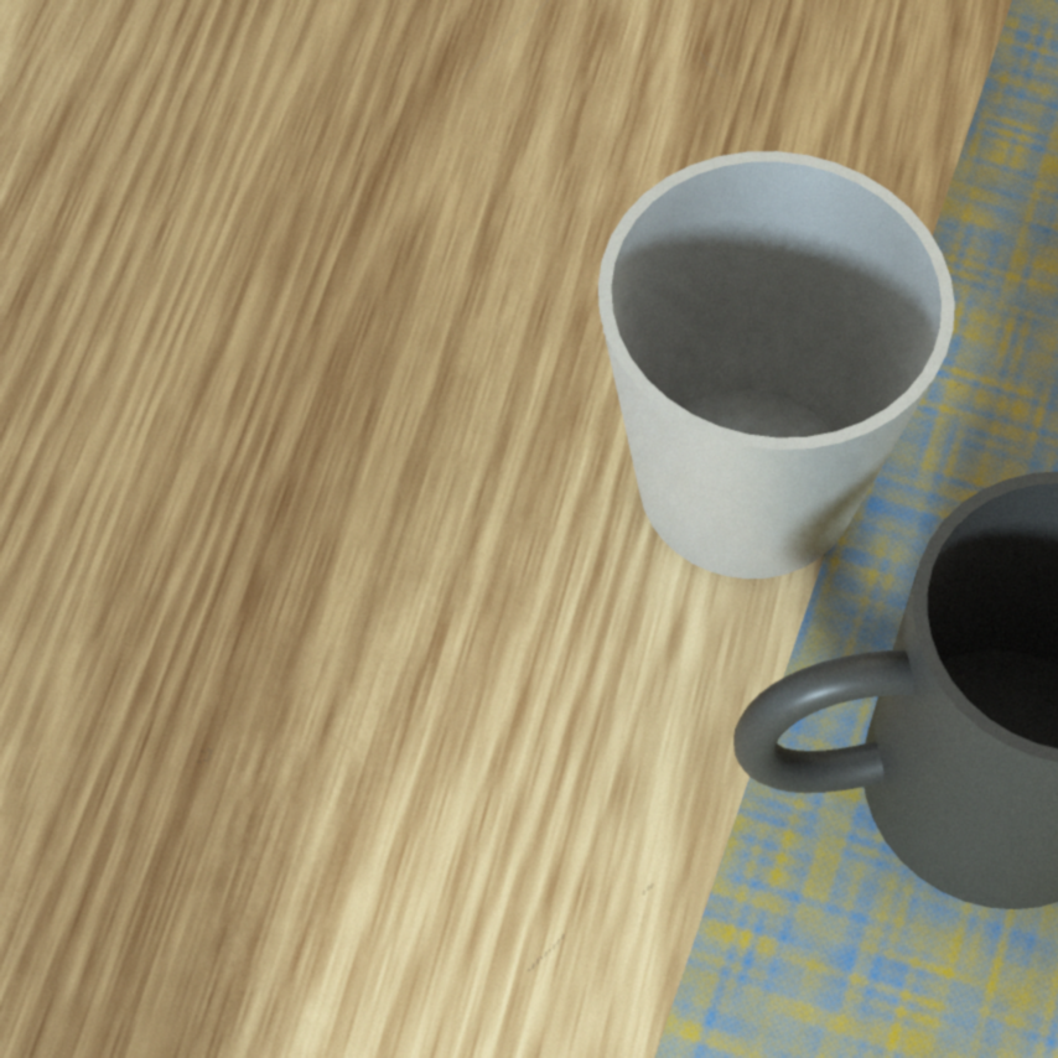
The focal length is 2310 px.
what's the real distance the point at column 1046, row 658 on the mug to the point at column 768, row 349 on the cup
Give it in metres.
0.108 m
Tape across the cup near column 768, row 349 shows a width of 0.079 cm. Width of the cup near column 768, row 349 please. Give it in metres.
About 0.079 m, going by the photo. Is 0.079 cm a typo?
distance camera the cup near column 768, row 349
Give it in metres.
0.603 m
